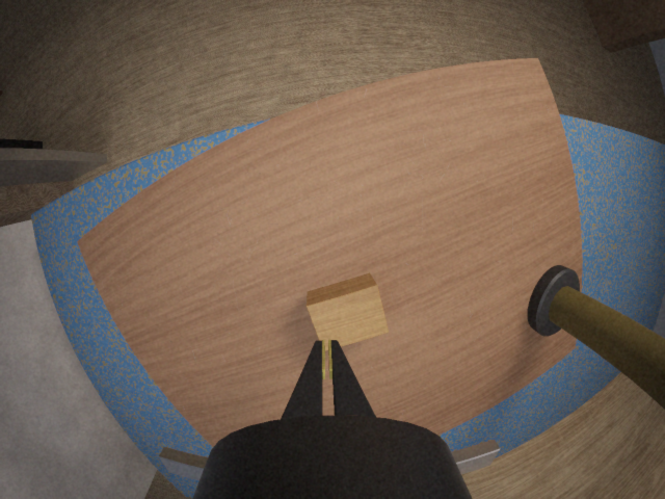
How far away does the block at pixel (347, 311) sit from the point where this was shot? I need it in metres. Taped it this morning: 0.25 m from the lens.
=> 0.25 m
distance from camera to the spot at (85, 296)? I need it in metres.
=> approx. 0.268 m
